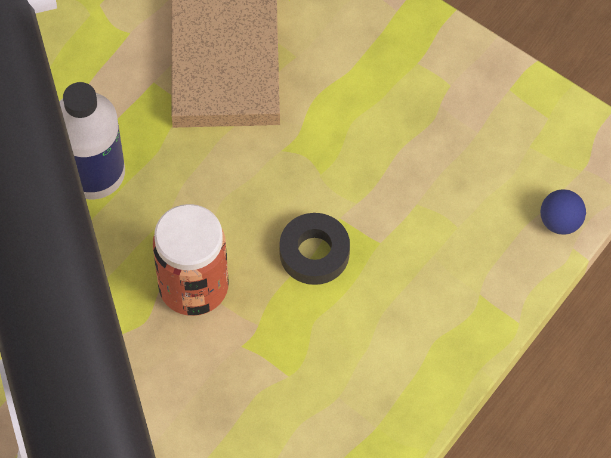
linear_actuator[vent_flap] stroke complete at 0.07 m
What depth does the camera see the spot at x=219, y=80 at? Close to 2.13 m.
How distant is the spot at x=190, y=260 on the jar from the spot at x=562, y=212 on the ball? 0.36 m
